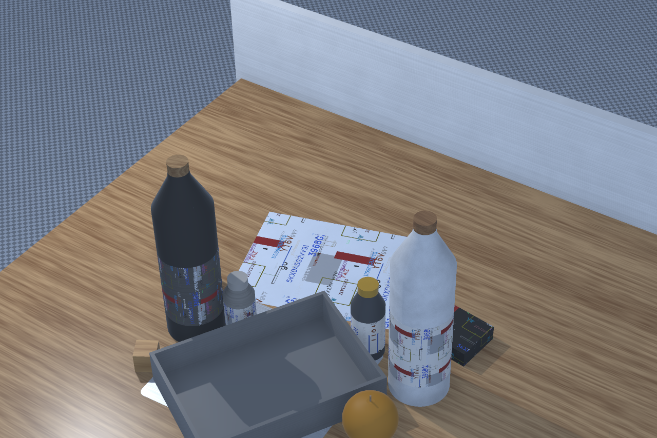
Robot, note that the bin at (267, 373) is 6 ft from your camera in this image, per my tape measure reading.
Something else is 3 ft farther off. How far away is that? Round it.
9 ft
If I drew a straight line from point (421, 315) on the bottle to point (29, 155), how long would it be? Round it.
6 ft
